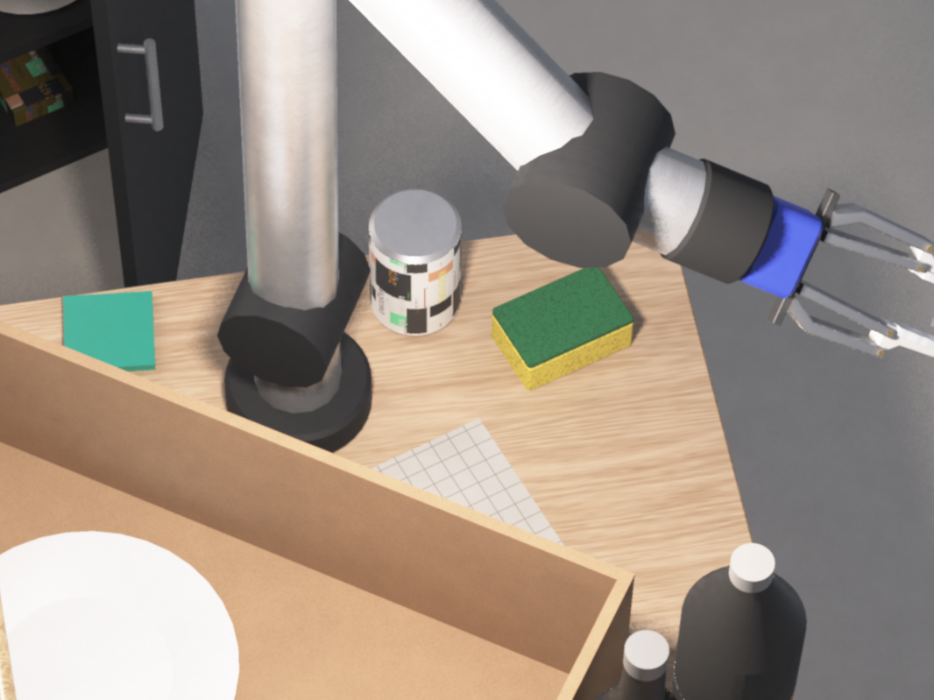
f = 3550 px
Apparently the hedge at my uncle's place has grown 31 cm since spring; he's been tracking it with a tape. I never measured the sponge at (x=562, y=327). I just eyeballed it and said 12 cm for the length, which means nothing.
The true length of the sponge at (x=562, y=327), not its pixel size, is 10 cm.
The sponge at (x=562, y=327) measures 7 cm across.
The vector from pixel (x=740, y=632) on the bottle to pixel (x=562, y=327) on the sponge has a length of 48 cm.
